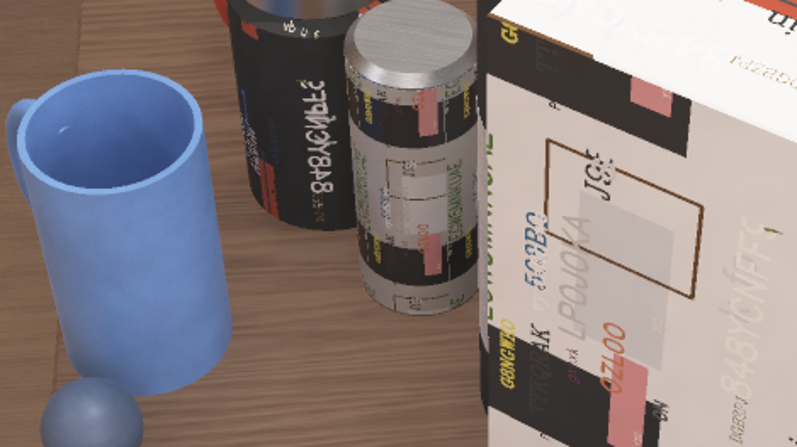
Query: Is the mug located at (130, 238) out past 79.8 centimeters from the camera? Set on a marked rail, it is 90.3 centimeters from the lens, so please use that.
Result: Yes.
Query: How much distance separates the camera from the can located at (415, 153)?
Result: 92.6 centimeters.
